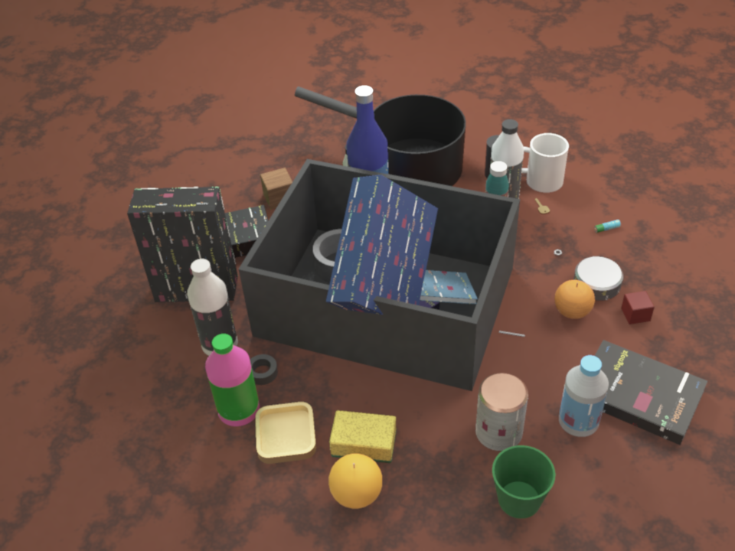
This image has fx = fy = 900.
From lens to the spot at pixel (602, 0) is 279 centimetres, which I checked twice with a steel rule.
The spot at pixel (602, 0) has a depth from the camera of 279 centimetres.
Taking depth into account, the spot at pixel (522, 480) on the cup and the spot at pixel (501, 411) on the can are 14 centimetres apart.
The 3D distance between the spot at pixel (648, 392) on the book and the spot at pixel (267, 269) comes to 79 centimetres.
